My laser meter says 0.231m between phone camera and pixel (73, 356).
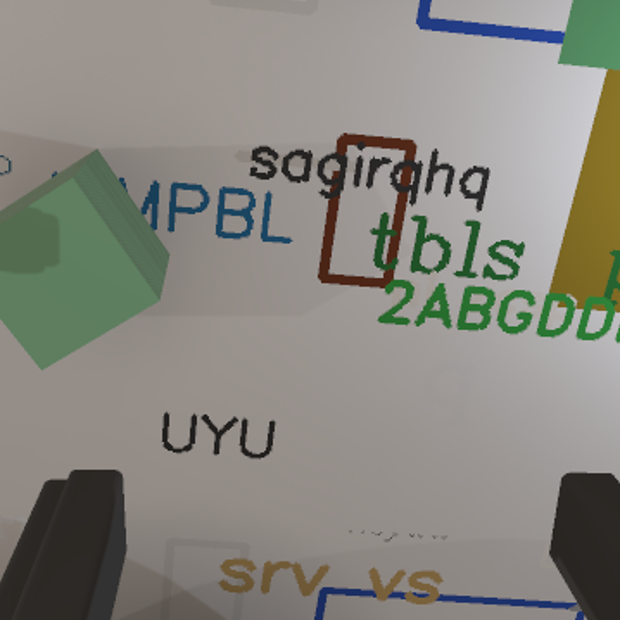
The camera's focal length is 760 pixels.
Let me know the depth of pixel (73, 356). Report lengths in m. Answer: The depth of pixel (73, 356) is 0.231m.
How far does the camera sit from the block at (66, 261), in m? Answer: The distance from the camera to the block at (66, 261) is 0.182m.
